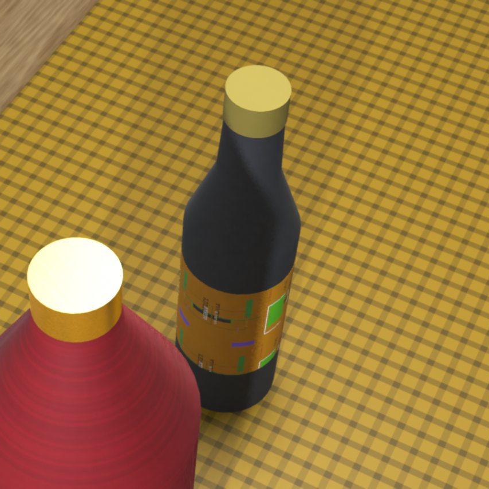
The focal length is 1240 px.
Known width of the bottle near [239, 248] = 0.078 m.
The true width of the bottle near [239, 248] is 0.078 m.
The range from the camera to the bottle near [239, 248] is 0.824 m.
